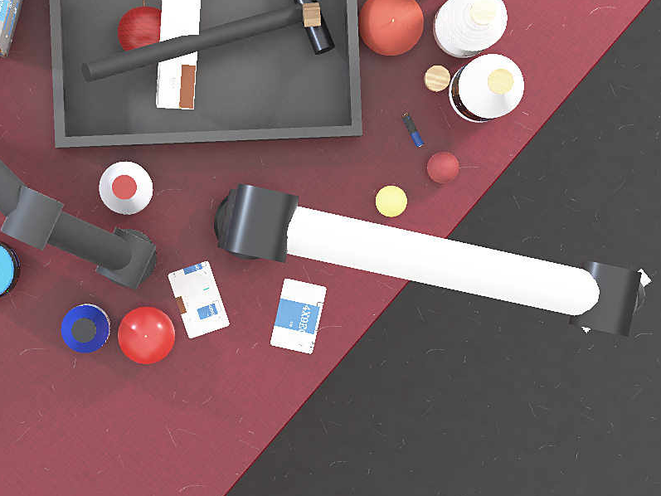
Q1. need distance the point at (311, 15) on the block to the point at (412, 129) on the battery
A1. 0.6 feet

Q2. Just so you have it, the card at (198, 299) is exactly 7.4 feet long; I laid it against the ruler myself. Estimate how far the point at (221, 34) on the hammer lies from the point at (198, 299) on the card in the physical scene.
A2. 1.1 feet

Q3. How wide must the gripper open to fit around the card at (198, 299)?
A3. 0.2 feet

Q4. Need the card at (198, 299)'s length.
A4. About 0.3 feet, going by the photo. Is 7.4 feet a typo?

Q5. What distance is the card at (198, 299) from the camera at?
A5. 13.6 feet

